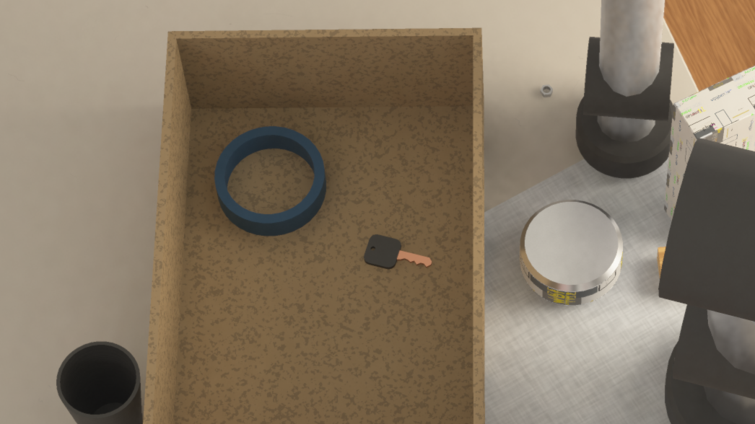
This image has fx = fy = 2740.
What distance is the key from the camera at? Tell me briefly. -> Its depth is about 229 cm.
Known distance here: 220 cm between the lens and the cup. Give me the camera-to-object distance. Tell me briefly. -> Using the given value, 220 cm.
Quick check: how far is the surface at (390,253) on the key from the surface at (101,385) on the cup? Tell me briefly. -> Straight line: 26 cm.
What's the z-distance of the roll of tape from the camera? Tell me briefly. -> 233 cm from the camera.
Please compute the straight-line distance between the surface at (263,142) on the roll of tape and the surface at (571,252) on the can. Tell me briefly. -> I get 28 cm.
